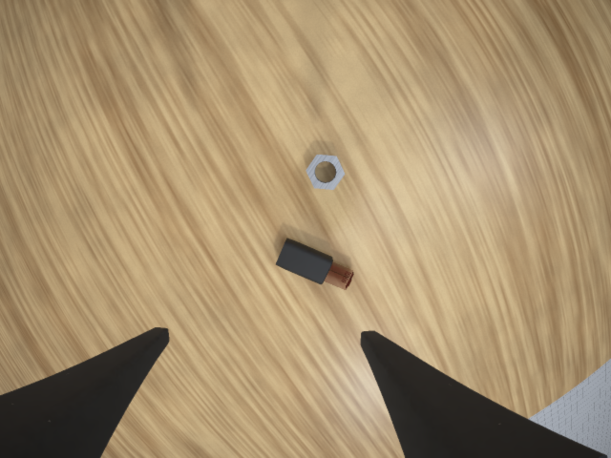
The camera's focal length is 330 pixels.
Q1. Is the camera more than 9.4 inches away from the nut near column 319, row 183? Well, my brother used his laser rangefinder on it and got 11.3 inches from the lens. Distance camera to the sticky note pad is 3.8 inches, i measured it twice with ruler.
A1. yes

